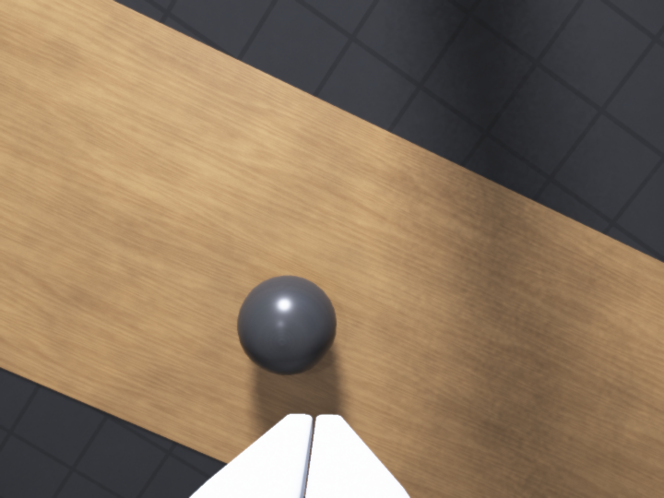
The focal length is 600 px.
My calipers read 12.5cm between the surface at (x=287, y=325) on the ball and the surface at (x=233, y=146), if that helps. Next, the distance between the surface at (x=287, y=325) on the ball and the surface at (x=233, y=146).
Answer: 12.5cm
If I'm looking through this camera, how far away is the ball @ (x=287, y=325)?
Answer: 35.5cm
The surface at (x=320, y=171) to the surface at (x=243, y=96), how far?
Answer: 6.9cm
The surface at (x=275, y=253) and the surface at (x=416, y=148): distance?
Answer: 11.7cm
